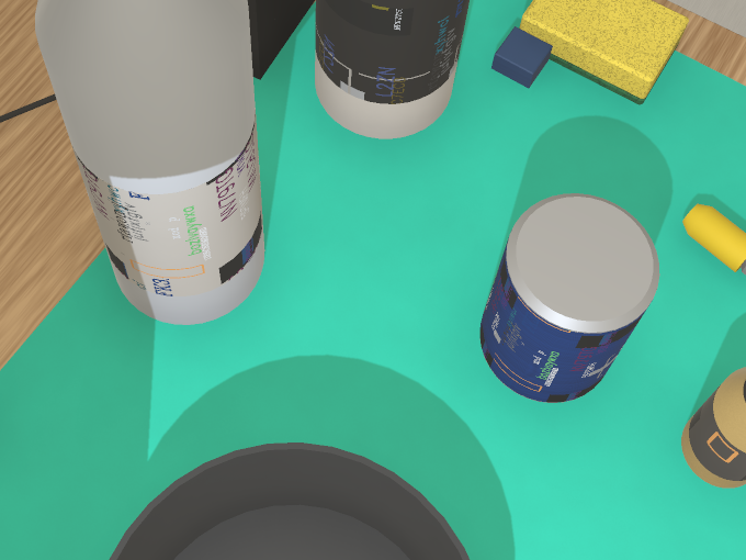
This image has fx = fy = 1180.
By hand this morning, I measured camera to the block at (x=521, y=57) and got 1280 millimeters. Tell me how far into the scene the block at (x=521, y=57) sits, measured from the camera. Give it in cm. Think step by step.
Distance = 128.0 cm (as stated)
No estimate is needed, so the answer is 128.0 cm.
